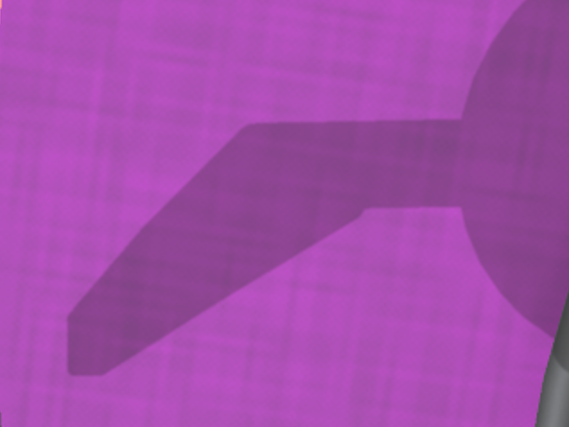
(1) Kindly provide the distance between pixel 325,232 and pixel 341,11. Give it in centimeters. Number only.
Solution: 4
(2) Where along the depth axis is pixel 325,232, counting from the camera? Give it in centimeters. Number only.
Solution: 15.5
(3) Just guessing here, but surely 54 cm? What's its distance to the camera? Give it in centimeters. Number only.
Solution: 15.5
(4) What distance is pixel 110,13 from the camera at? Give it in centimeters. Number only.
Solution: 15
